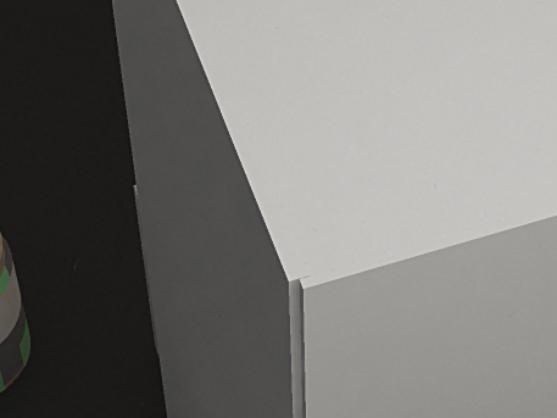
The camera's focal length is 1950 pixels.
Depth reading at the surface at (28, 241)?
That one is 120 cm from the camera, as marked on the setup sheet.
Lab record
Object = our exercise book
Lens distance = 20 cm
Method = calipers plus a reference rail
120 cm
